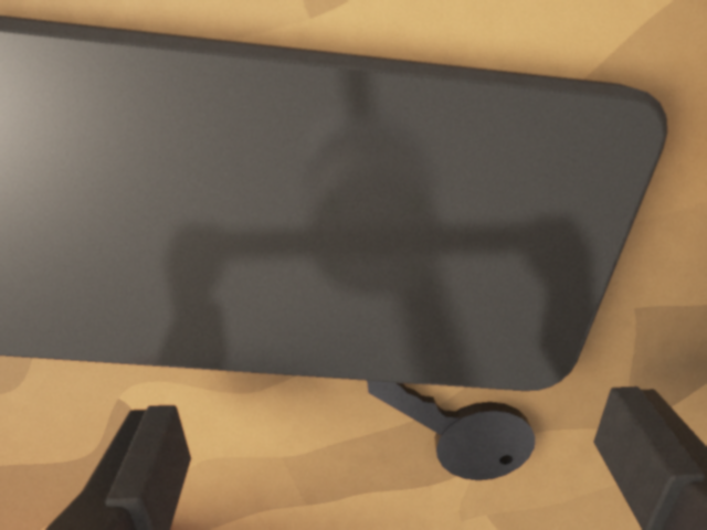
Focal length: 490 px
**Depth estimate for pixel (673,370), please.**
131 mm

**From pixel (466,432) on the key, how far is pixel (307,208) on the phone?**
79 mm

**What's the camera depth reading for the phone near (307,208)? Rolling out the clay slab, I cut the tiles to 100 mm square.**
99 mm

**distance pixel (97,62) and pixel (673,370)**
151 mm

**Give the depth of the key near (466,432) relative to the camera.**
136 mm

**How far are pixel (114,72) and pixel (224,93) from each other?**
19 mm

